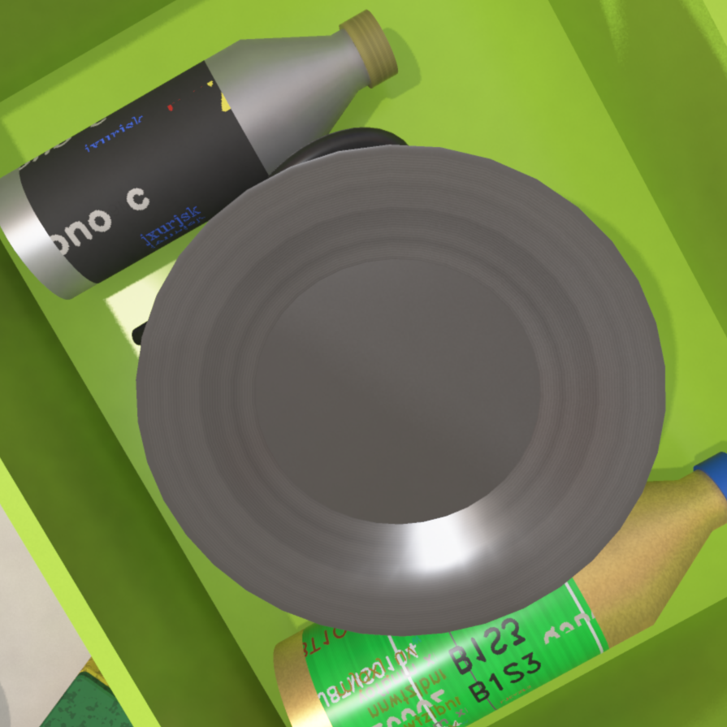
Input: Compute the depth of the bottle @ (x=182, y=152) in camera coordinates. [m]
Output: 0.331
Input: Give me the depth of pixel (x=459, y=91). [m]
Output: 0.389
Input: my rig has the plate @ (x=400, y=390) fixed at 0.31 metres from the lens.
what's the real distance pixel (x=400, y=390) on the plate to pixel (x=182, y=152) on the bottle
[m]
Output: 0.13
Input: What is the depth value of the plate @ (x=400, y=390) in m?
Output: 0.31
